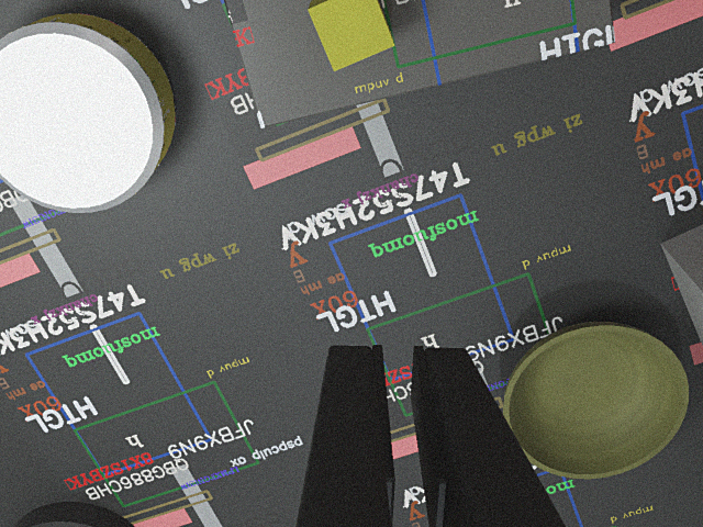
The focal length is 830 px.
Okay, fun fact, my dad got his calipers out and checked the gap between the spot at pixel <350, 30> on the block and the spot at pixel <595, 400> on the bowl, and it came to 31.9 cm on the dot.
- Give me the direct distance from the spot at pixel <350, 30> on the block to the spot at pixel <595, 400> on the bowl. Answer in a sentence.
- That's given as 31.9 cm.
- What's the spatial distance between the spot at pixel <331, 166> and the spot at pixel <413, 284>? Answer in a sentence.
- It comes to 9.4 cm.
